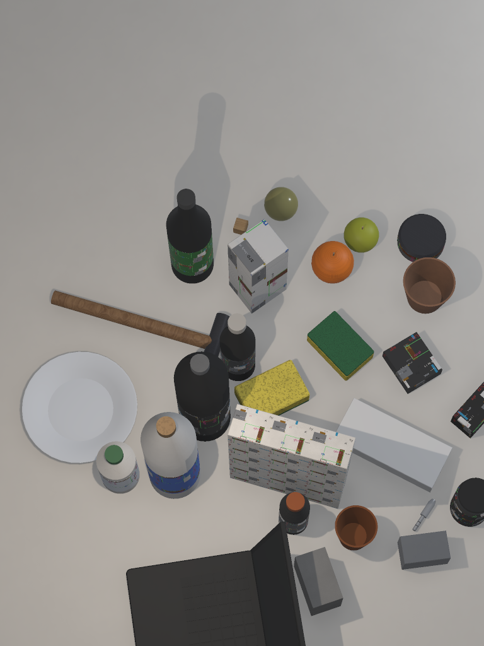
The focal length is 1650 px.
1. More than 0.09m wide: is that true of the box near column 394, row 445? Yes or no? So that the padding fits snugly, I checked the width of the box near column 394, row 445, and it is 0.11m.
yes
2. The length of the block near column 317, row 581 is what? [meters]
about 0.13m
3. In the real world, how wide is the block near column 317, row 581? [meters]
about 0.08m
